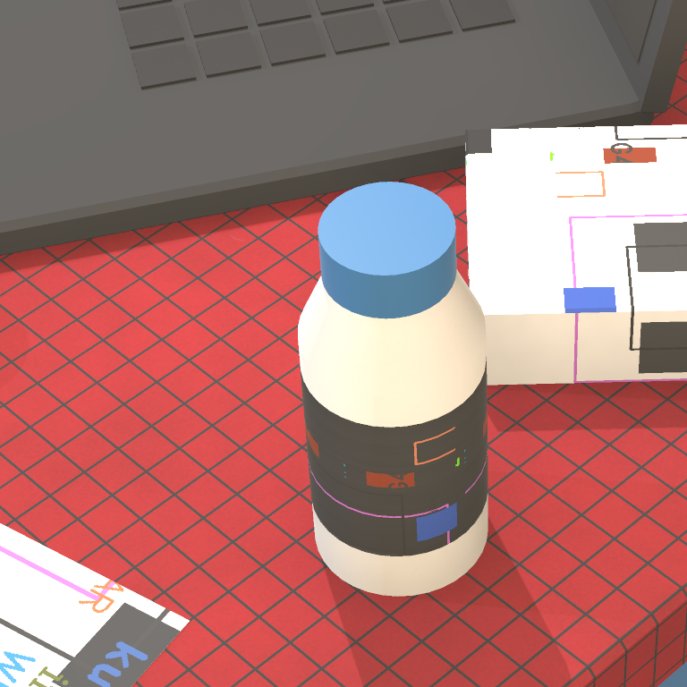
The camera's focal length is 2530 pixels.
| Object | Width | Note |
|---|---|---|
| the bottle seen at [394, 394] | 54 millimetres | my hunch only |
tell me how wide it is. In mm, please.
42 millimetres
